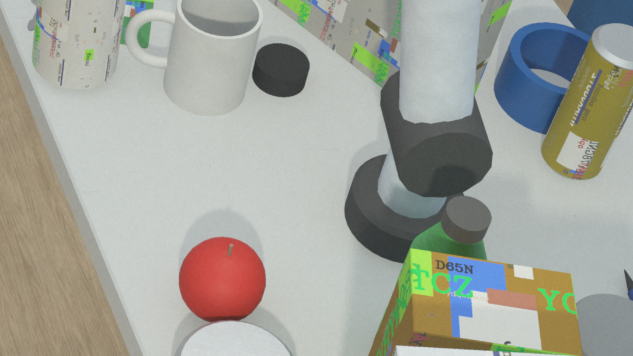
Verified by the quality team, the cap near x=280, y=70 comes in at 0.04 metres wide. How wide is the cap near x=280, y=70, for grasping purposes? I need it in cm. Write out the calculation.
Actual size = 4.0 cm, as given
Answer: 4.0 cm
